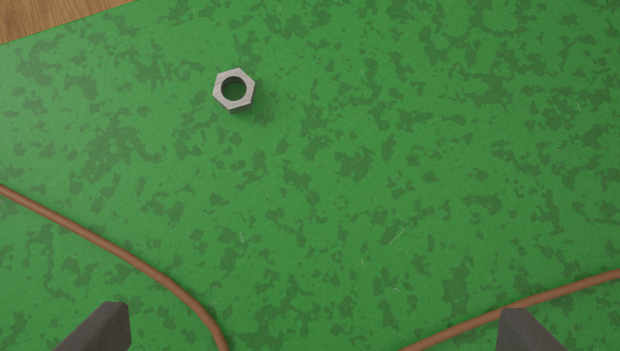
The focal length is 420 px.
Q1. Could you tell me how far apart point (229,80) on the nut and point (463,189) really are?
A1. Around 133 mm.

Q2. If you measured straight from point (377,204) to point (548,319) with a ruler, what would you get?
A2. 104 mm or so.

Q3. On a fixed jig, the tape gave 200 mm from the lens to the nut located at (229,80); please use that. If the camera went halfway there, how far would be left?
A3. Going by the figure you gave, it's 100 mm.

